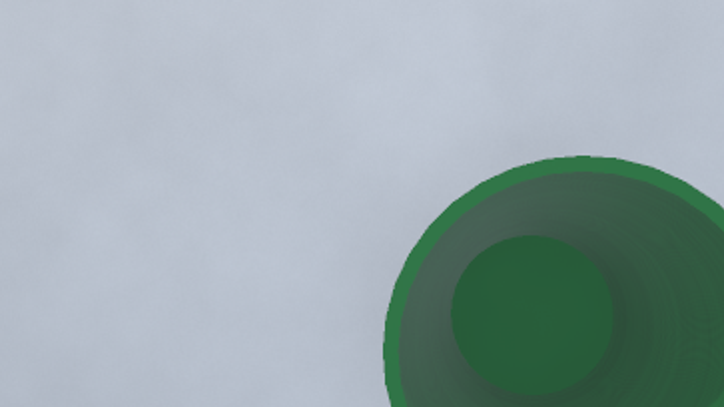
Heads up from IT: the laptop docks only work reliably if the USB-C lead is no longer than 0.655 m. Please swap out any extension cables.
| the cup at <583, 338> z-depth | 0.232 m |
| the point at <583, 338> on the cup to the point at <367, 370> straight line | 0.064 m |
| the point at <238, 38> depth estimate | 0.251 m |
